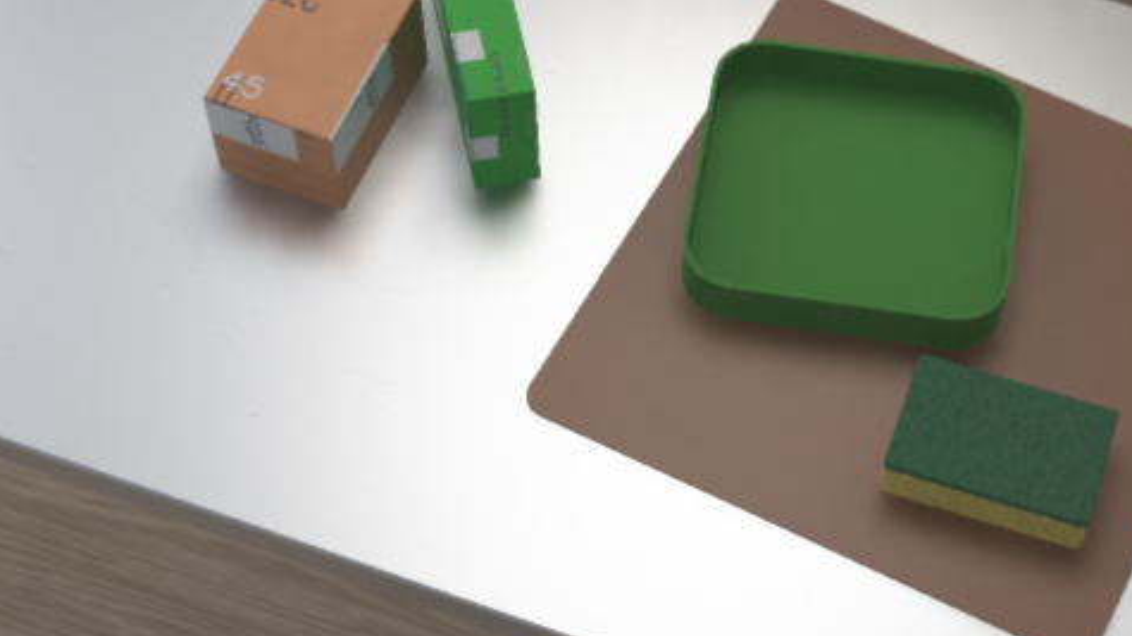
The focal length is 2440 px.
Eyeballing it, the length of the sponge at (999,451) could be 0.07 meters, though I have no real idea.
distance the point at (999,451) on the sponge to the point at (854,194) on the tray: 0.2 meters
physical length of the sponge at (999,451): 0.11 meters
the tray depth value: 1.43 meters
